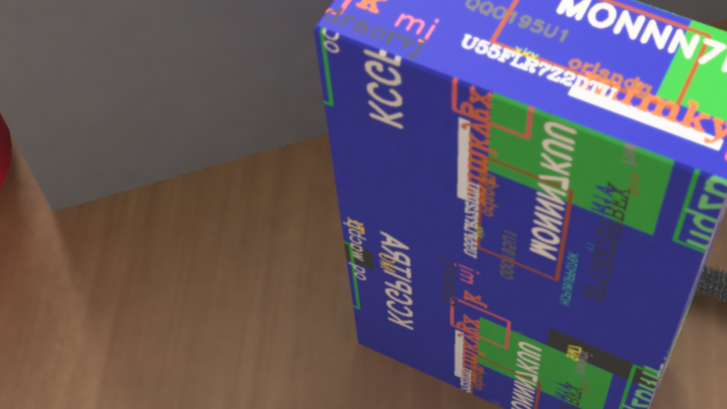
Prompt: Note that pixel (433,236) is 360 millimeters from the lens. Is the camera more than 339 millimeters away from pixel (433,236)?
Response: Yes

